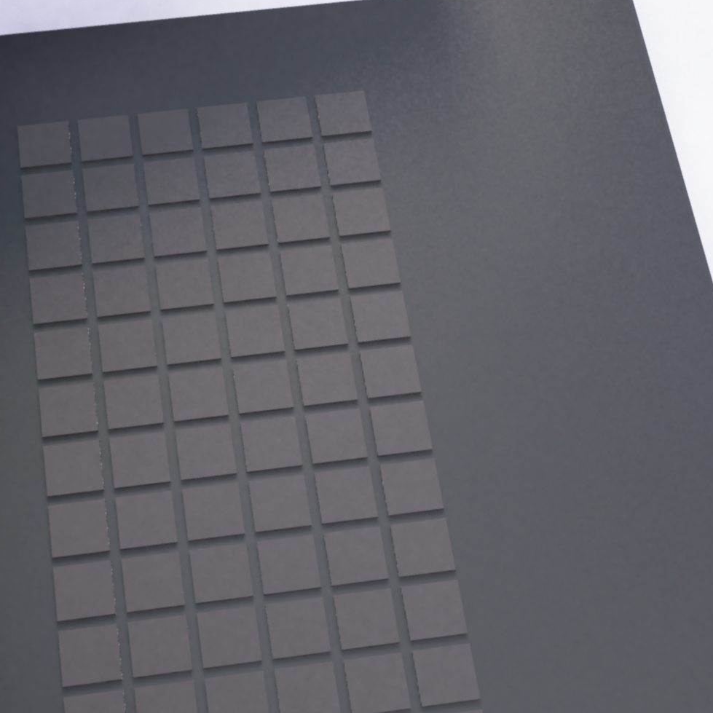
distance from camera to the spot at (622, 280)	58cm
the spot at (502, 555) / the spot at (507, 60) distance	18cm
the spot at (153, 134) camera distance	60cm
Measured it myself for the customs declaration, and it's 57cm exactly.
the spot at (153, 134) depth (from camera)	57cm
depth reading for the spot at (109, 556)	50cm
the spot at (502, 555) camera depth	51cm
